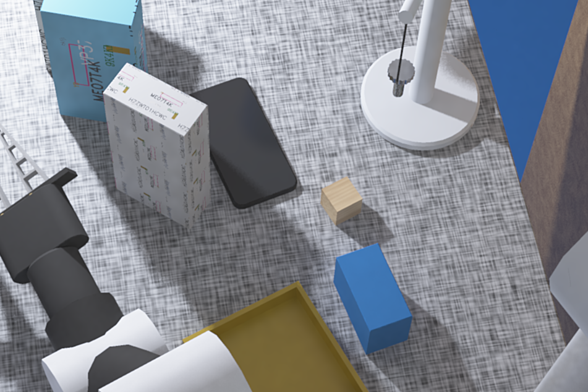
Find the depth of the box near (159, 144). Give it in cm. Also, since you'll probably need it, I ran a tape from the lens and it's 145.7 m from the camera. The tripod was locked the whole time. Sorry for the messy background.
About 145.7 cm, going by the photo. Is 145.7 m a typo?
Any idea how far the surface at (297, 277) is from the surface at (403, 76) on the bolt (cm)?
27.1 cm.
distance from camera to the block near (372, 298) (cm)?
148 cm.
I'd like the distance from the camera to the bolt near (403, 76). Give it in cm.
137.4 cm.
